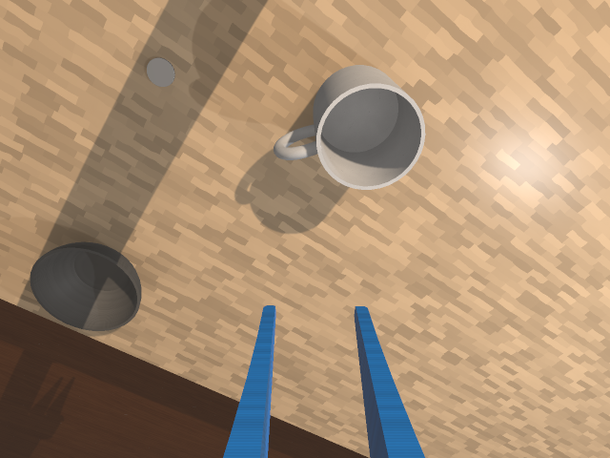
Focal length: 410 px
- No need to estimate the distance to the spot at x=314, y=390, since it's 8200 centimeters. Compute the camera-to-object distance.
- It looks closer to 56.3 centimeters, so I'd double-check that 8200 centimeters.
